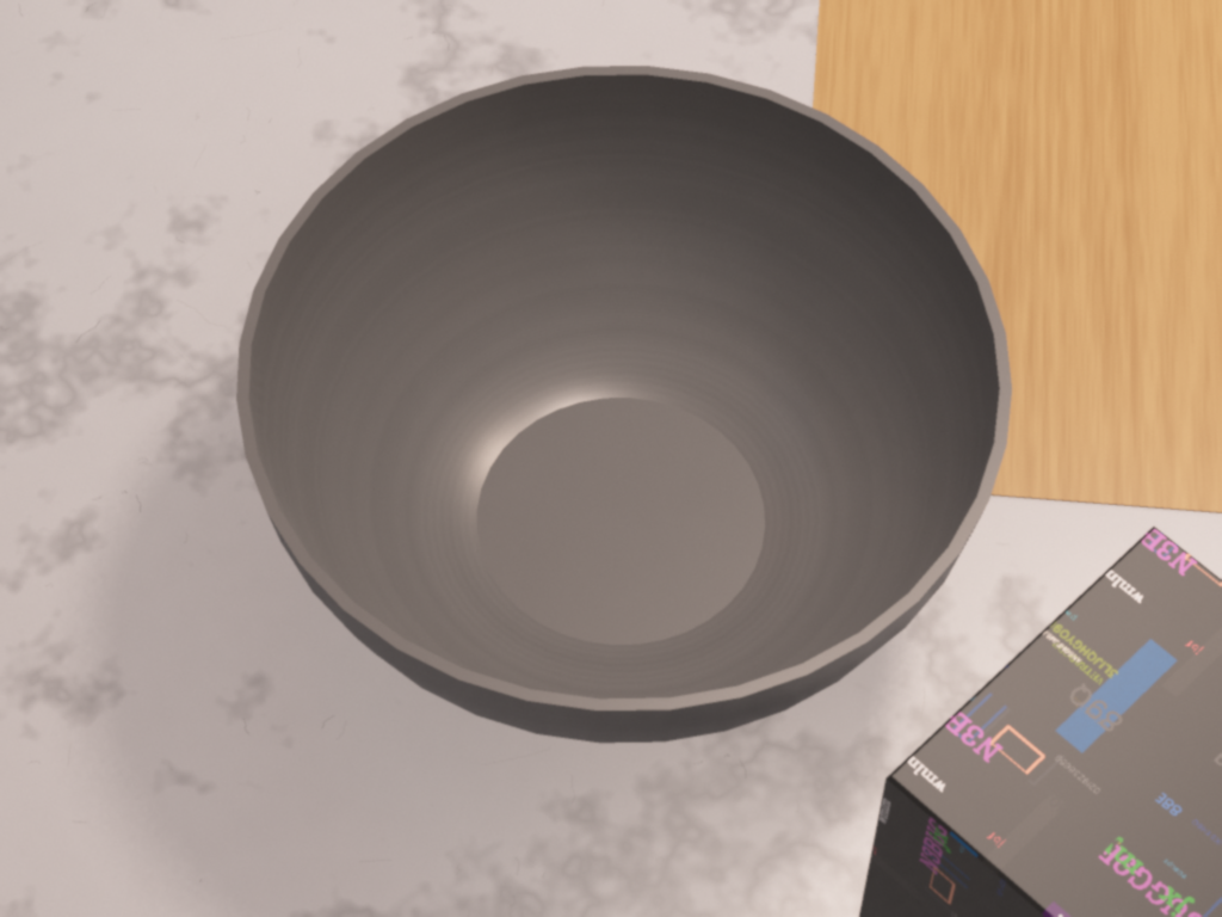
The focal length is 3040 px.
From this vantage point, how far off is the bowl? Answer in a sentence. It's 81.4 cm away.
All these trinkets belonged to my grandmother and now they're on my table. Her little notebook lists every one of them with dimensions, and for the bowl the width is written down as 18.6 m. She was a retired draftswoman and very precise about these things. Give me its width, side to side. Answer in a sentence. Roughly 18.6 cm. The 18.6 m figure must have the wrong number or unit.
